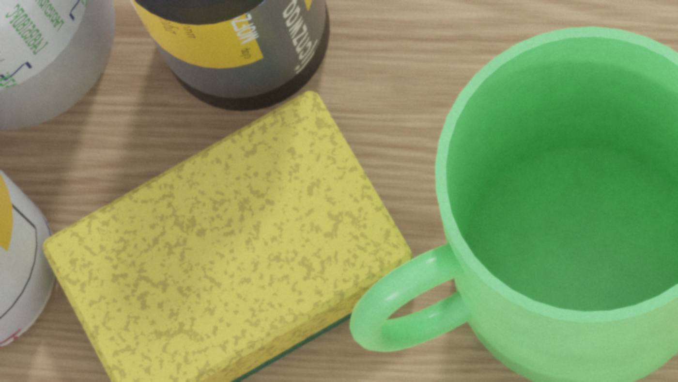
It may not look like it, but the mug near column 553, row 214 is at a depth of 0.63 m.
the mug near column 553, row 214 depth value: 0.63 m
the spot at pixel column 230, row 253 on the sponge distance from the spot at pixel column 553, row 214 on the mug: 0.11 m
